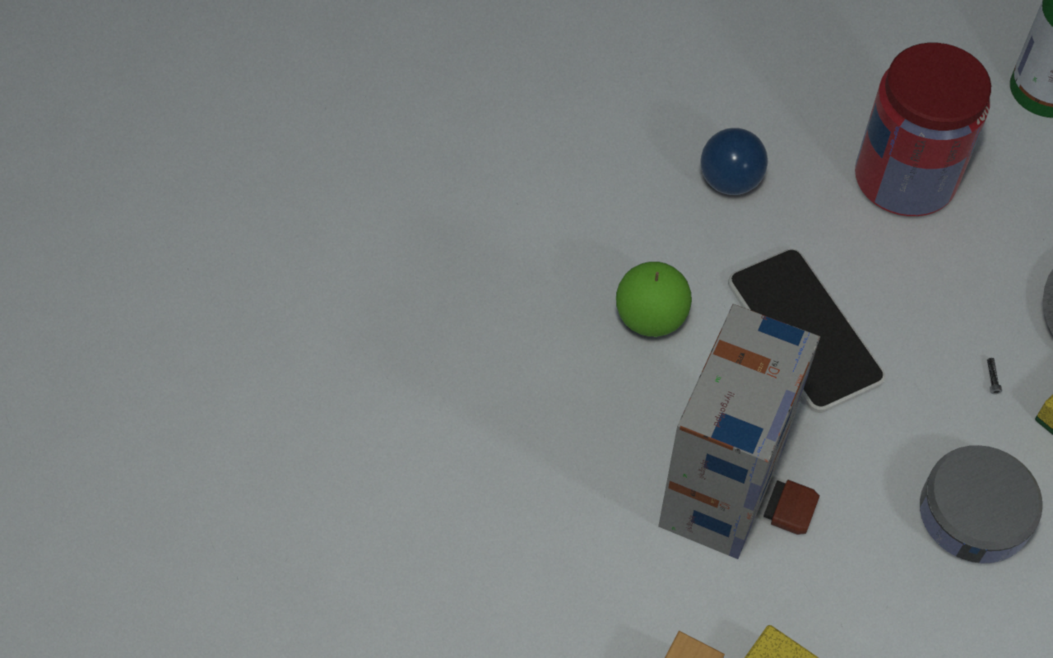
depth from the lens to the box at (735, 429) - 1.03 metres.
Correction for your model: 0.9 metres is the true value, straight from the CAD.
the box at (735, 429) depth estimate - 0.9 metres.
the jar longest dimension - 0.13 metres.
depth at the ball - 1.13 metres.
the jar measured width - 0.08 metres.
